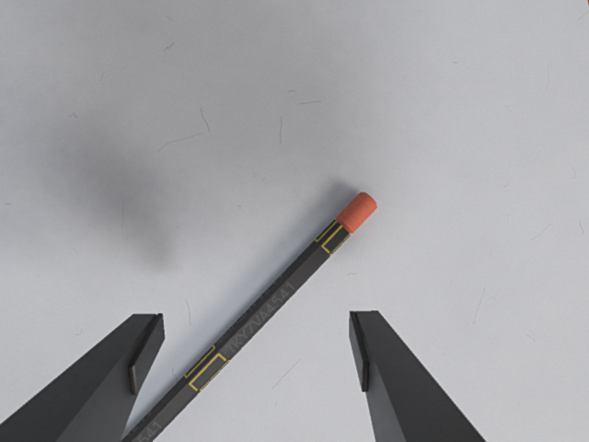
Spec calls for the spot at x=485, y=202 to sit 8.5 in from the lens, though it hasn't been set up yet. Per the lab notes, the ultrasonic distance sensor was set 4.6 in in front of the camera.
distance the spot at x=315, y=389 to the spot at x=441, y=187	3.4 in
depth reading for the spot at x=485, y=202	7 in
